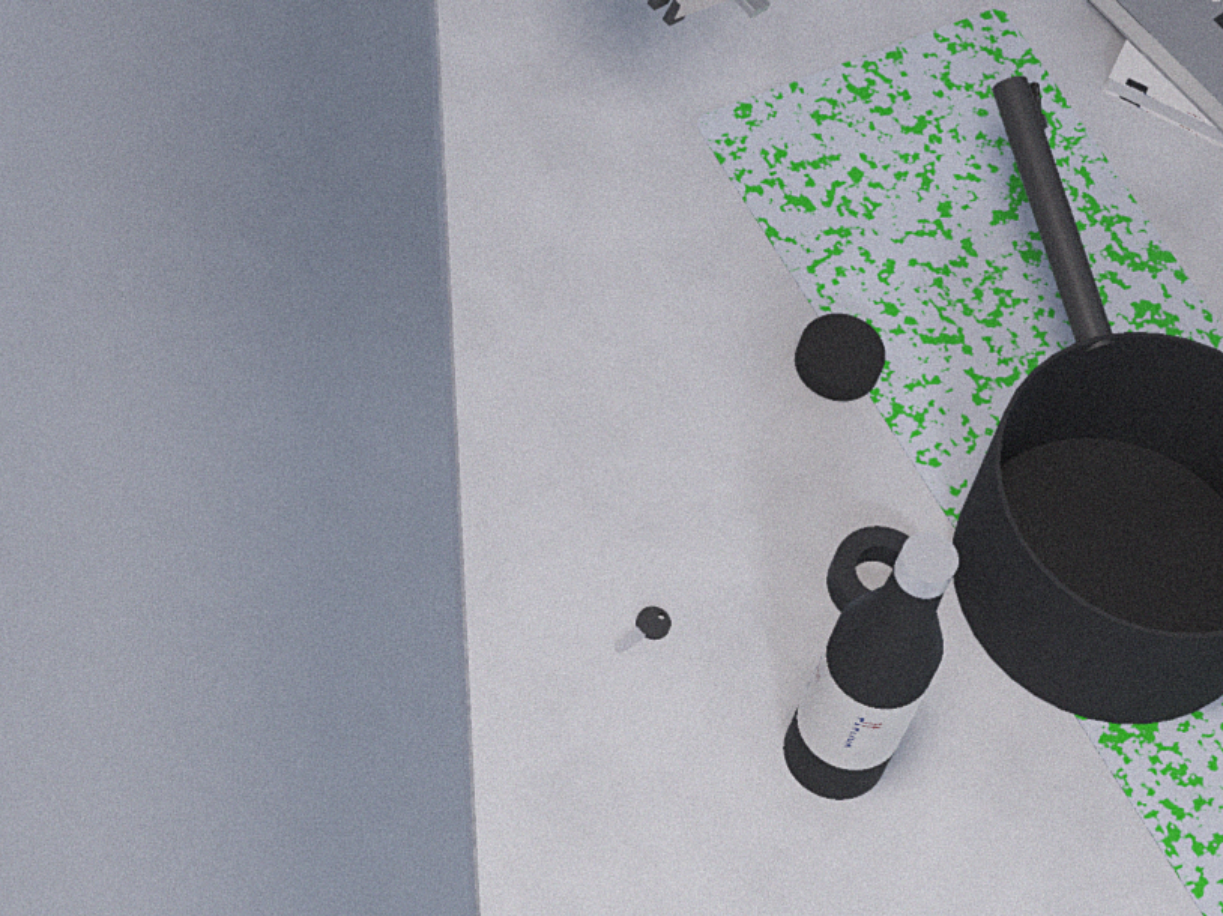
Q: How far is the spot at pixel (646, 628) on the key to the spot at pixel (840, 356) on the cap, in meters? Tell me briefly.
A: approx 0.22 m
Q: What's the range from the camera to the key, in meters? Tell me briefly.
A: Approximately 2.12 m.
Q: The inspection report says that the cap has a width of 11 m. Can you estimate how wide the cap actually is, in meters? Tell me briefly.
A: Roughly 0.05 m. The 11 m figure must have the wrong number or unit.
